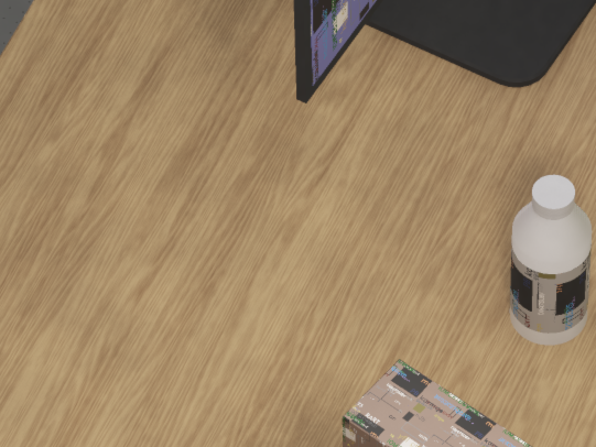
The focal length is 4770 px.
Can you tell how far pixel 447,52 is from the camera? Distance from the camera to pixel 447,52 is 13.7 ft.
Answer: 13.7 ft
